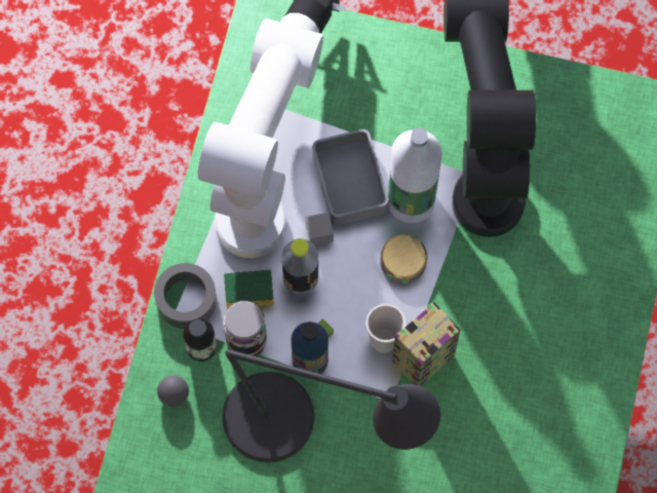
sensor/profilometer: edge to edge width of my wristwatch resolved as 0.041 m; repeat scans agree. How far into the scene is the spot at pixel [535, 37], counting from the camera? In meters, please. 4.62 m
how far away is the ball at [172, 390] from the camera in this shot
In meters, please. 3.44 m
